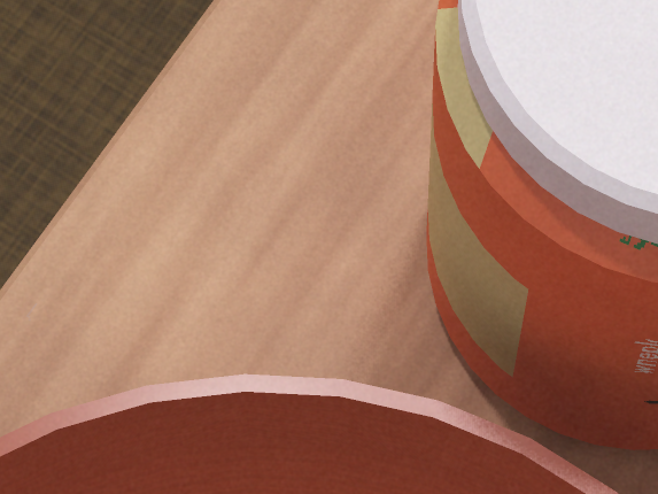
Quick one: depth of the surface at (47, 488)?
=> around 14.2 in
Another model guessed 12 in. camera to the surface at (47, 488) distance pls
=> around 14.2 in
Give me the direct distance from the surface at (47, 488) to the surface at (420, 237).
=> around 3.9 in
